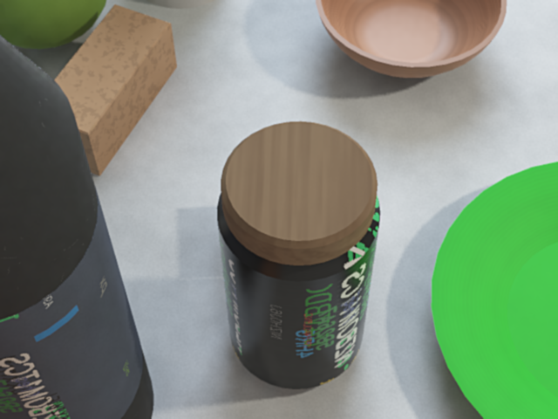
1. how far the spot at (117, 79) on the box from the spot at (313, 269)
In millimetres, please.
Approximately 192 mm.
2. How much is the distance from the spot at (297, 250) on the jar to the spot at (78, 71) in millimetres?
Approximately 210 mm.
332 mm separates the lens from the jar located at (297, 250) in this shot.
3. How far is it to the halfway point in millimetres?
166 mm.
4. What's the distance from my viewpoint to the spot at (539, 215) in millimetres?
Approximately 473 mm.
